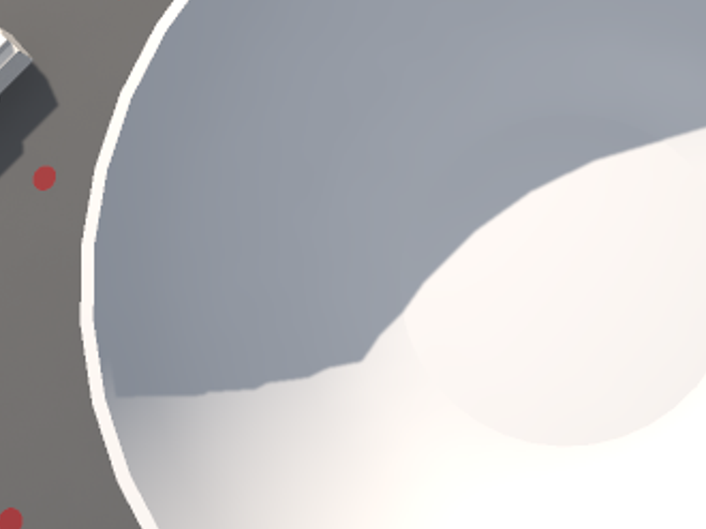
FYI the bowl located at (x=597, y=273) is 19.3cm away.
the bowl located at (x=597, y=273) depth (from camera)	19.3cm
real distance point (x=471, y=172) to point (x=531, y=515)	7.4cm
